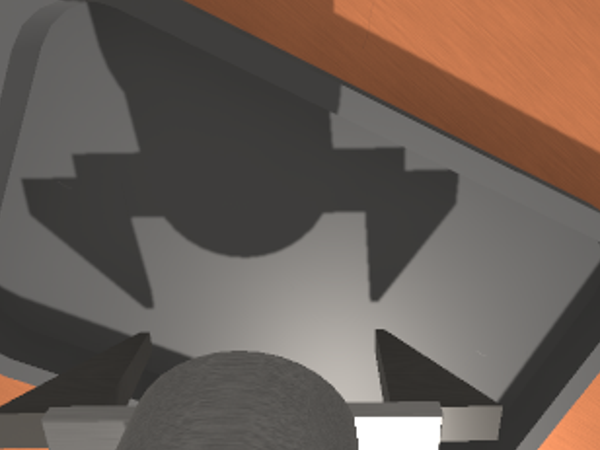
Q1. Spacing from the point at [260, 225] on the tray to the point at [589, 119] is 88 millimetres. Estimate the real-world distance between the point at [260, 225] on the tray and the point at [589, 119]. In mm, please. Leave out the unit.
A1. 88

